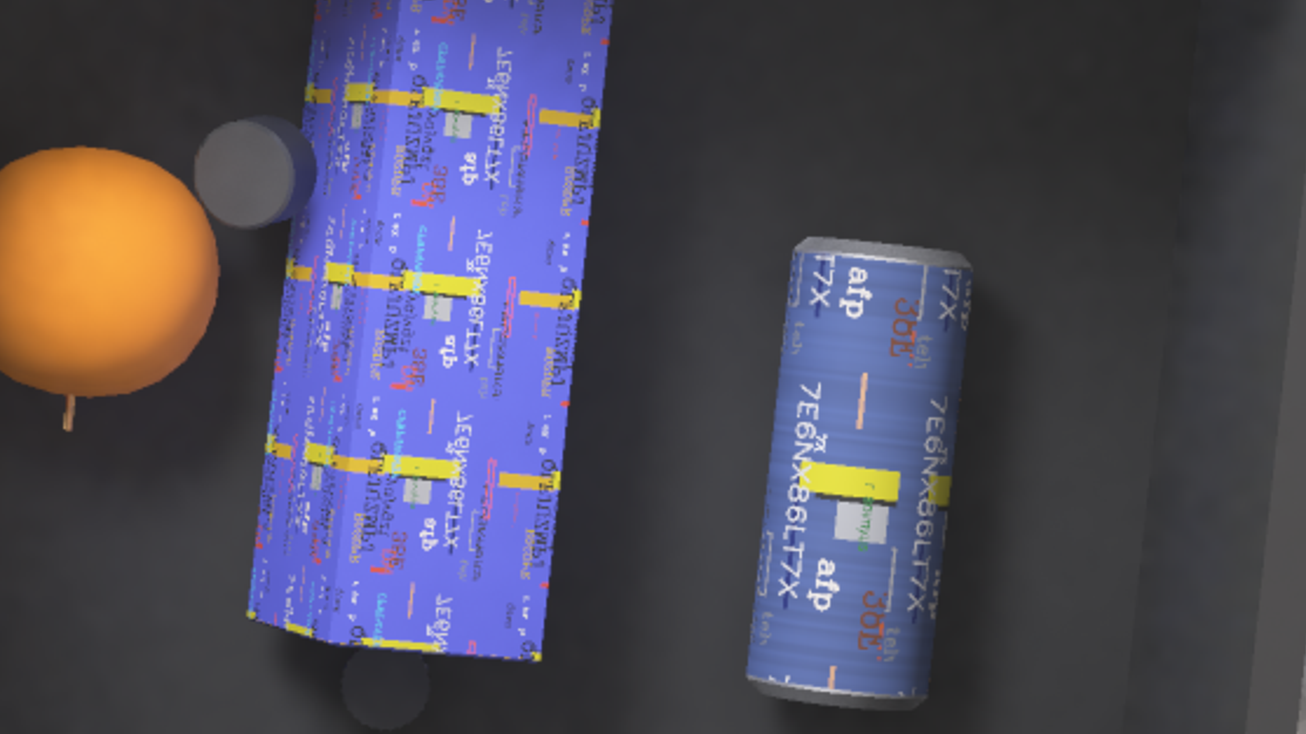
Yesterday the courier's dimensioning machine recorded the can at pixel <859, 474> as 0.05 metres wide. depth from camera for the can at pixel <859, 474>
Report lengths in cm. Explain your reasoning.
Actual size ≈ 5.0 cm (as stated)
Edges: (769, 464), (948, 484)
Apparent size = sqrt((948 - 769)^2 + (484 - 464)^2) = 180 px
Focal length ≈ 5180 px
Depth = focal length * actual size / apparent size = 5180 * 5.0 / 180 = 143.9 cm
